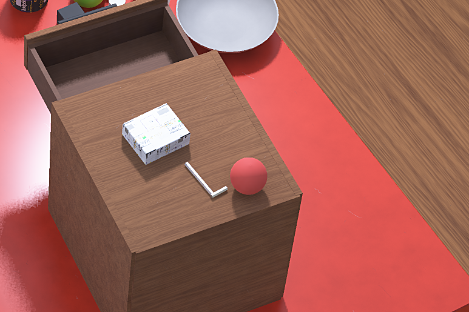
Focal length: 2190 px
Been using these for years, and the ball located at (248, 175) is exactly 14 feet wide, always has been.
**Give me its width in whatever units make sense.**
That 14 feet doesn't fit this picture. I'd estimate 0.2 feet.

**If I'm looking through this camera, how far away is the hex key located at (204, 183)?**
Approximately 11.4 feet.

